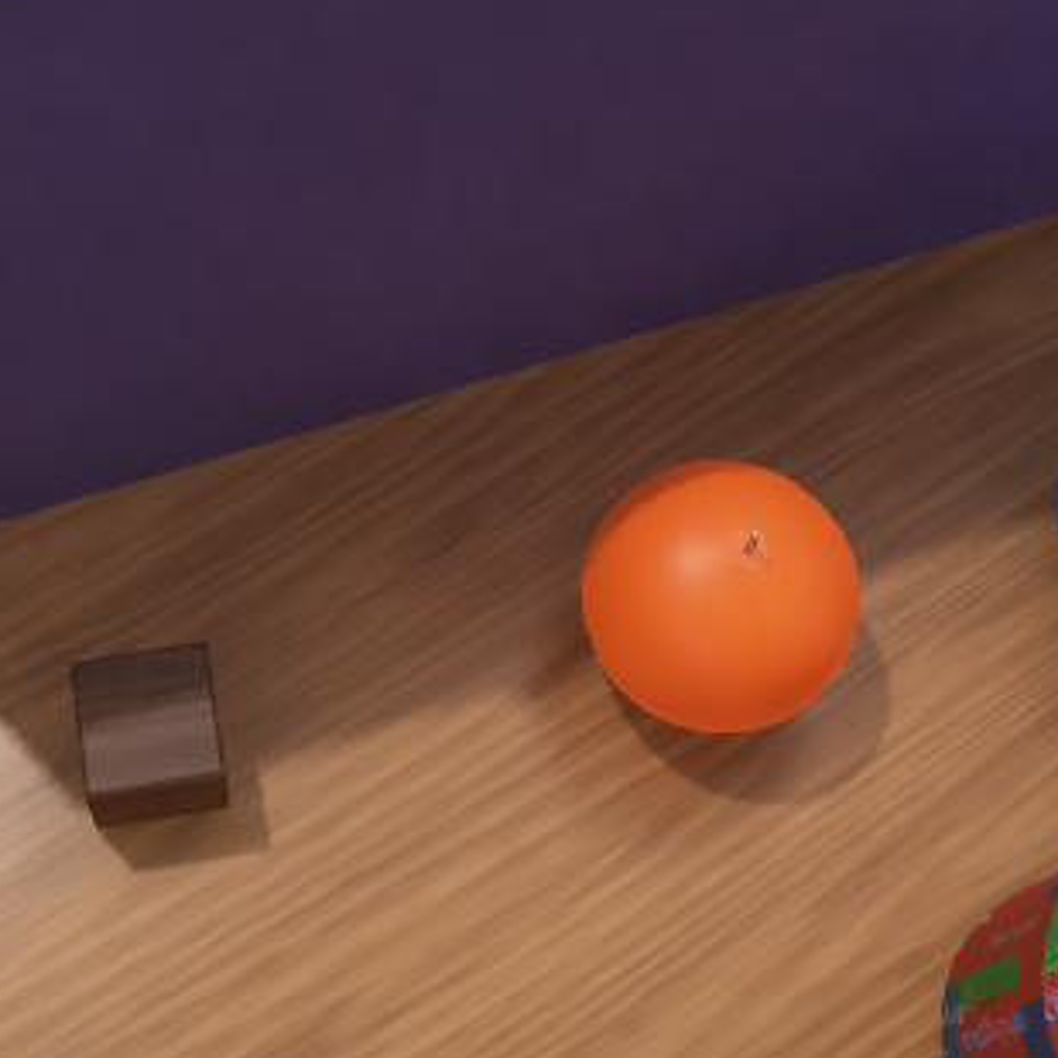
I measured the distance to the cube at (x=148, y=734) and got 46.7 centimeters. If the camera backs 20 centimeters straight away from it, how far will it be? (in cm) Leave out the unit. 66.7
